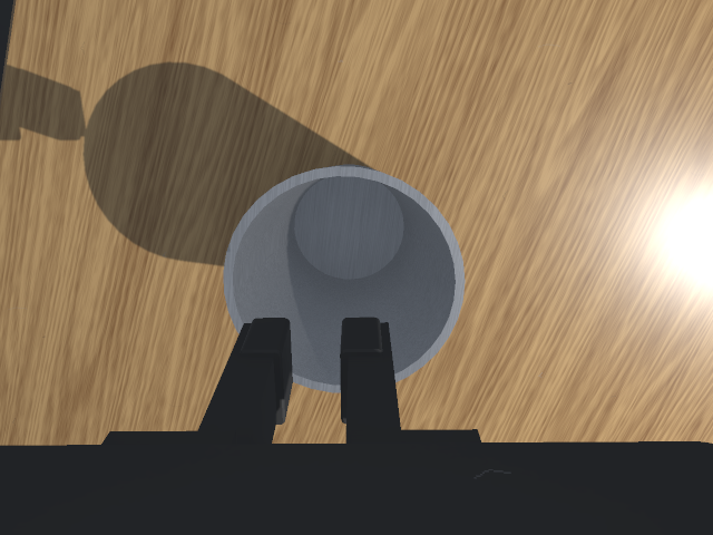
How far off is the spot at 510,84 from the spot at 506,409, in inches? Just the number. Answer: 6
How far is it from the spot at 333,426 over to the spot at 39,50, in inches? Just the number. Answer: 8.3
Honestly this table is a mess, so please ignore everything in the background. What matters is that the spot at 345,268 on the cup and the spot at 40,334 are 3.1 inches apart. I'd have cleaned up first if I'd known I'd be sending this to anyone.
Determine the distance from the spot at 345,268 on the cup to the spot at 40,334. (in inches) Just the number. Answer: 3.1
